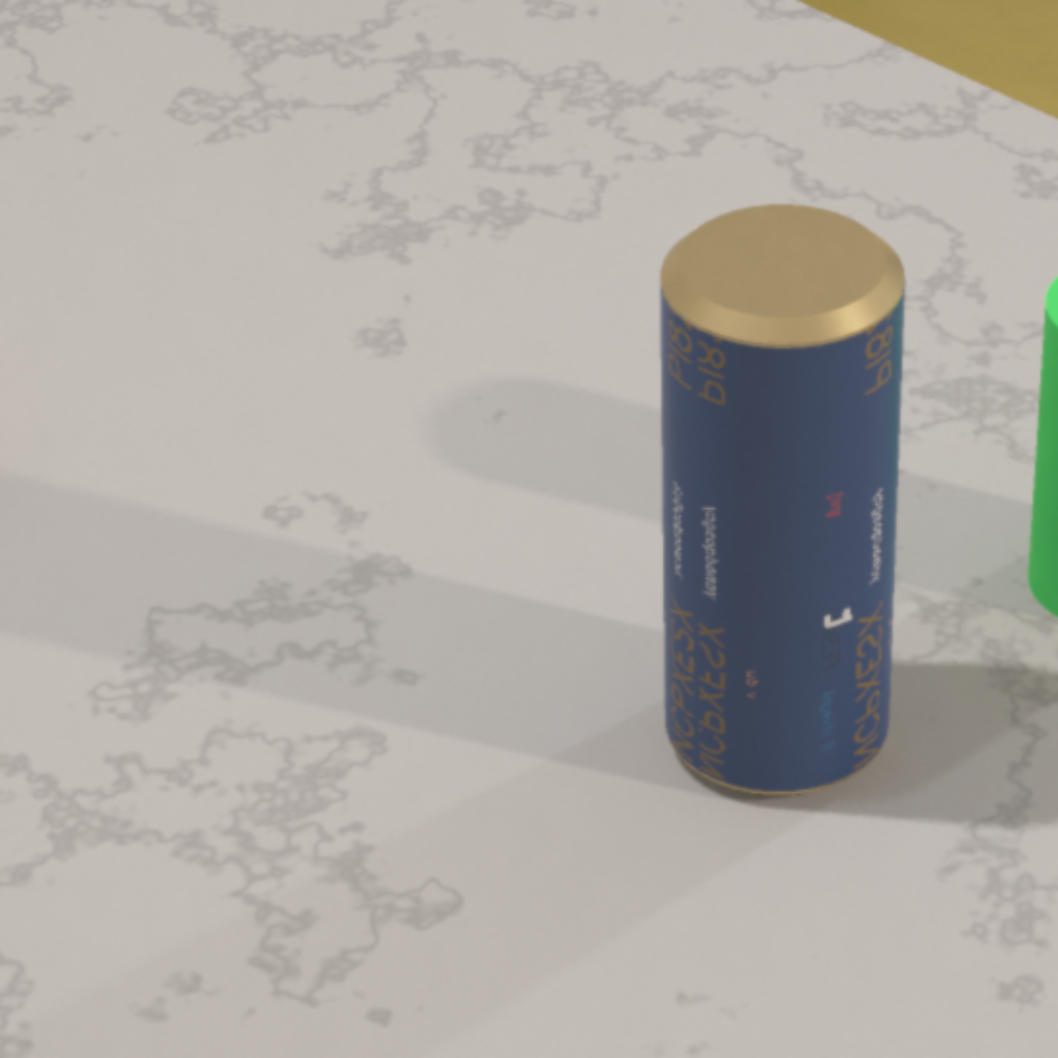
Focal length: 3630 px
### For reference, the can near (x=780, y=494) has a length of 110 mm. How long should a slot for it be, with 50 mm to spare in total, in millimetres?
160 mm

